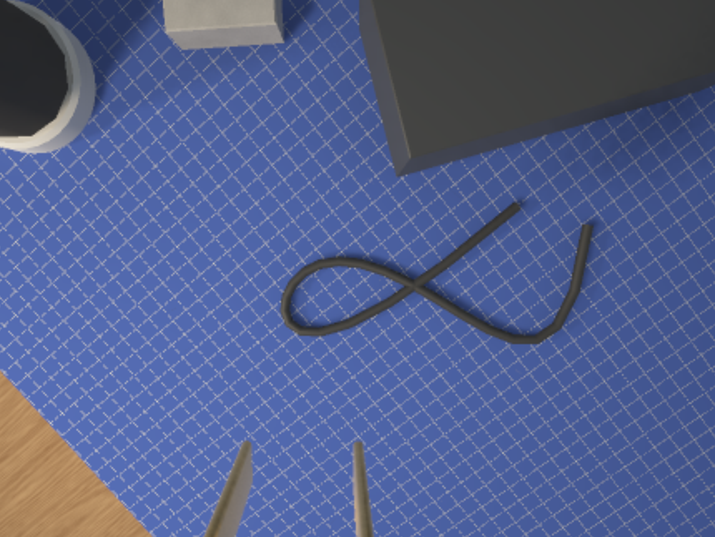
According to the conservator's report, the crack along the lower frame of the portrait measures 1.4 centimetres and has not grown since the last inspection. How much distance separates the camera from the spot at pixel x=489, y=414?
32.9 centimetres
